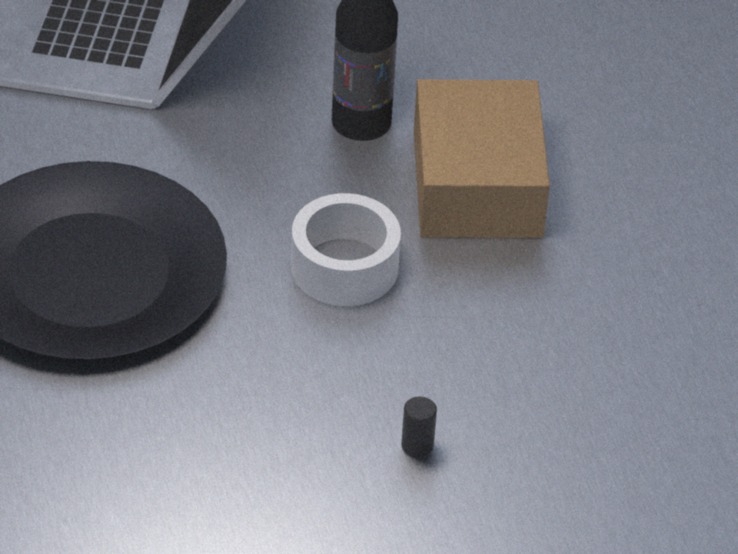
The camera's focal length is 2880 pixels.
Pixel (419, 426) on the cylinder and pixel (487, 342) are 16 cm apart.
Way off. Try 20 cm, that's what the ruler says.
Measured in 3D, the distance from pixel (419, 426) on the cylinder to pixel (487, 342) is 20 cm.
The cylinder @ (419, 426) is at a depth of 311 cm.
